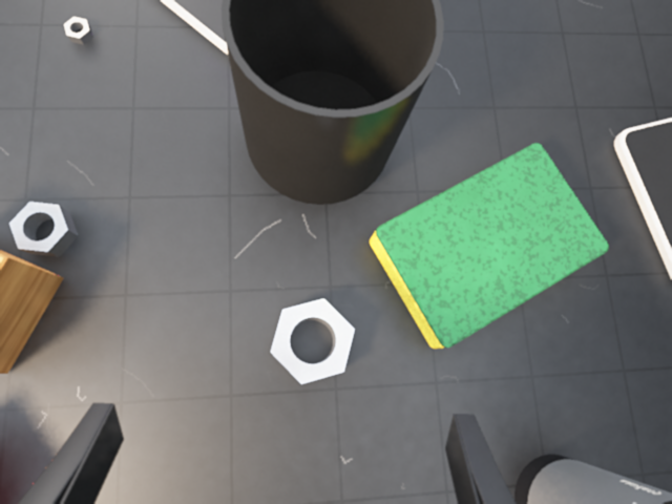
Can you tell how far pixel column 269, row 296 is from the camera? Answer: 268 mm.
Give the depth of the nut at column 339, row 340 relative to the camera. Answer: 246 mm.
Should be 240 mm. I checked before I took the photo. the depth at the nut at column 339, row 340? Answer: 240 mm.
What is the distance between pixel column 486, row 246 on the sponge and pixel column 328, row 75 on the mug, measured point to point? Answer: 140 mm.
